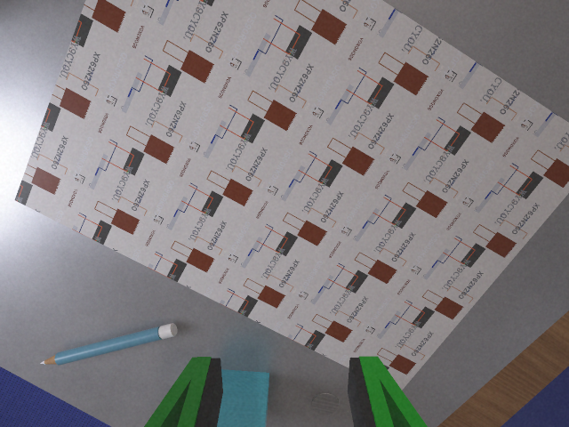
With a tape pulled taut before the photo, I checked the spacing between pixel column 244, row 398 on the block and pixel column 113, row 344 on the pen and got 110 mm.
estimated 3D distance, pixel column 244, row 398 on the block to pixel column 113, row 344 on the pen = 110 mm.
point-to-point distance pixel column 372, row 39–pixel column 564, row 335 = 265 mm.
